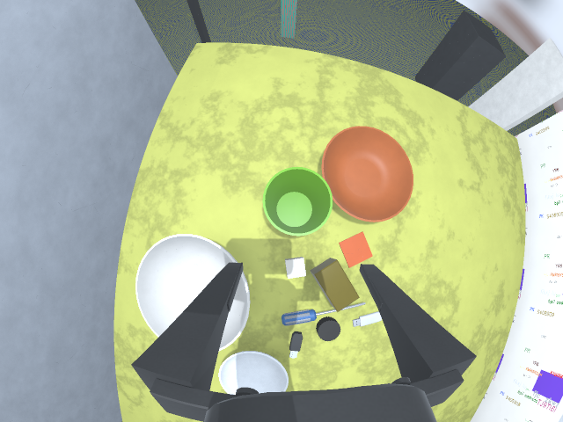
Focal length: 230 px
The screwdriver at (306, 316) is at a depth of 32.1 centimeters.
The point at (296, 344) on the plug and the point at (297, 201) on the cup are 23.1 centimeters apart.
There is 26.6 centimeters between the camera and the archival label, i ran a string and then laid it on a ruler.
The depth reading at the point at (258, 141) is 38 centimeters.
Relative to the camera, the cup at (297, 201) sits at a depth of 36.1 centimeters.
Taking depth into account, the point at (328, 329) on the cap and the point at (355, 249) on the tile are 13.6 centimeters apart.
